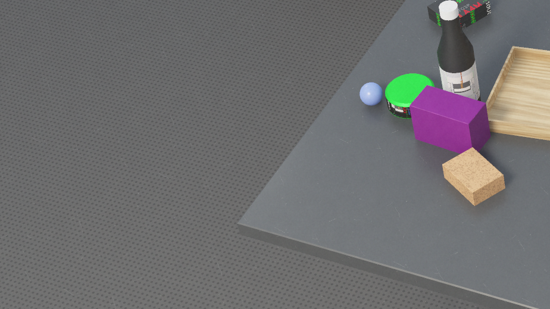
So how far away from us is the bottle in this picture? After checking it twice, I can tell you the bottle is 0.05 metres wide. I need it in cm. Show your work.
Physical size = 5.0 cm (as stated)
Opposite edges: (437, 54), (473, 49)
Size in the image = √((473 - 437)² + (54 - 49)²) = 36 px
Focal length ≈ 1580 px
Distance from the camera = focal length · physical size / size in the image = 1580 · 5.0 / 36 = 219.4 cm
